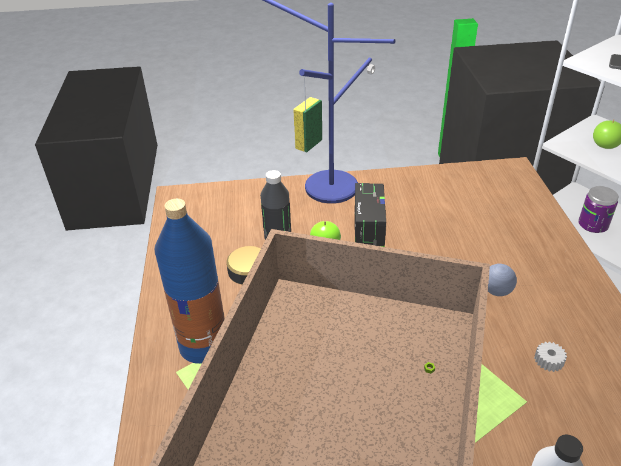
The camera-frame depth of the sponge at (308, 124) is 127 centimeters.
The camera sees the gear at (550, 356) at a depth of 104 centimeters.
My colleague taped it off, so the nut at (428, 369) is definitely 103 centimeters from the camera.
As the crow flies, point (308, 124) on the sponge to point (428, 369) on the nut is 55 centimeters.
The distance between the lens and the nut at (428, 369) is 103 centimeters.
